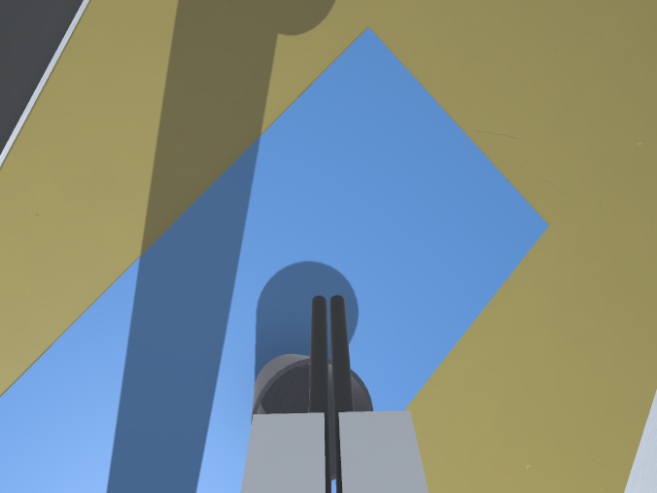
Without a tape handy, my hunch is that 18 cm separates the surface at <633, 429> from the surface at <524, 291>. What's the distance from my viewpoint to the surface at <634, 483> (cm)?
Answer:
127.2 cm
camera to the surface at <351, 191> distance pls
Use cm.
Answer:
38.8 cm
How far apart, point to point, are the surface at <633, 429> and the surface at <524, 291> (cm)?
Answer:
17.6 cm
